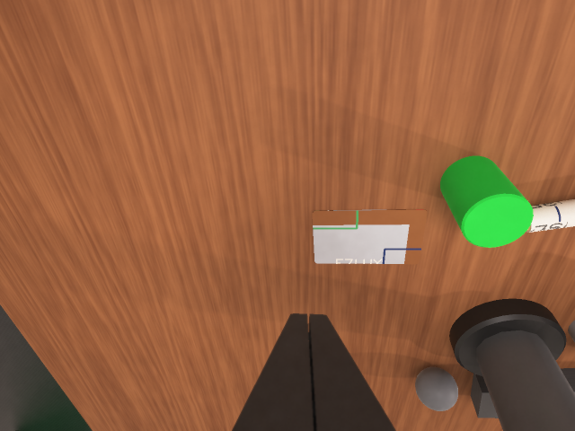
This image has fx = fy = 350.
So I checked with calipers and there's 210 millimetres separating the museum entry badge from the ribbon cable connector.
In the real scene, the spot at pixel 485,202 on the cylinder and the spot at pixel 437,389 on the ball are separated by 224 millimetres, point to point.
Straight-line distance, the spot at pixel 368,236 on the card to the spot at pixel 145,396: 379 millimetres.
